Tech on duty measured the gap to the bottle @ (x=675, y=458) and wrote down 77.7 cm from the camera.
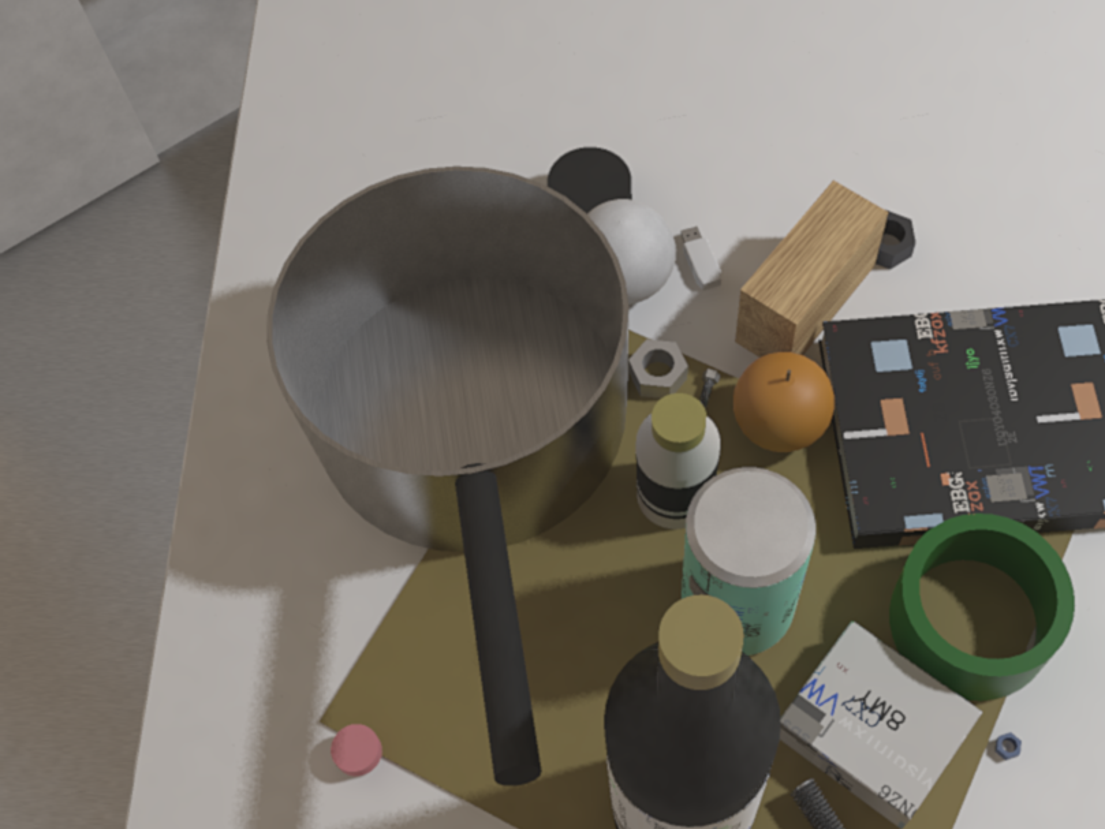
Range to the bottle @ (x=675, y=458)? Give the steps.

Distance from the camera ≈ 77.7 cm (from the question)
No estimate is needed, so the answer is 77.7 cm.
